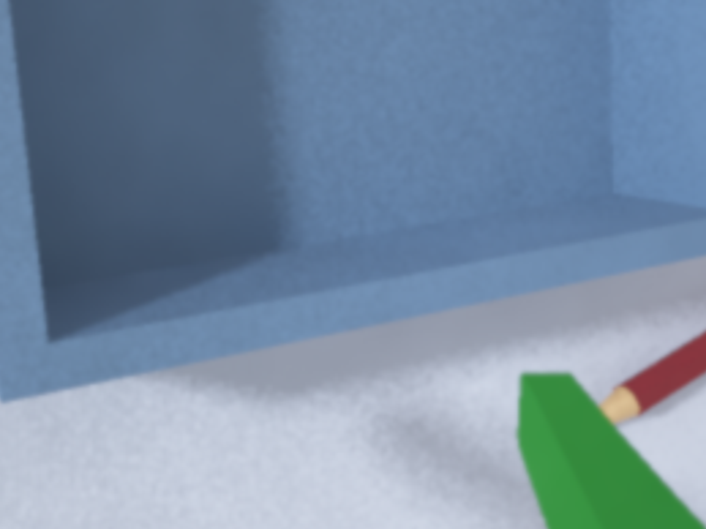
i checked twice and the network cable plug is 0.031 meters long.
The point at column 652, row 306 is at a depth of 0.271 meters.
